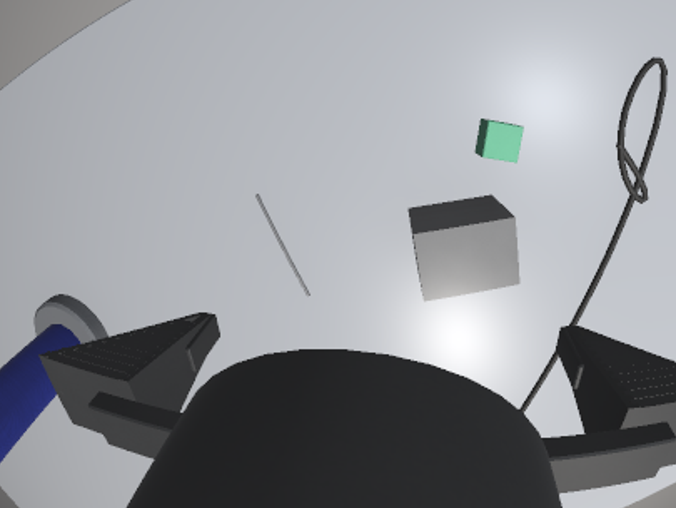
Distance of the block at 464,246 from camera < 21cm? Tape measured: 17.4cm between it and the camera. yes
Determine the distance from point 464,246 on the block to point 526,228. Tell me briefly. 6cm
